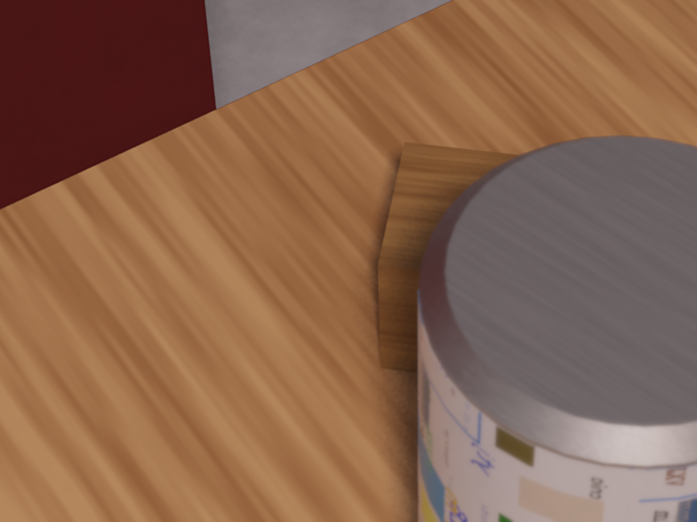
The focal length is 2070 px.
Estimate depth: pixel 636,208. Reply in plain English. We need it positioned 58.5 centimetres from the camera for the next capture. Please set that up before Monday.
The z-distance from the camera to pixel 636,208 is 32.6 centimetres.
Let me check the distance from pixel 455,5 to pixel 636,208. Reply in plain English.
Straight-line distance, pixel 455,5 to pixel 636,208: 21.7 centimetres.
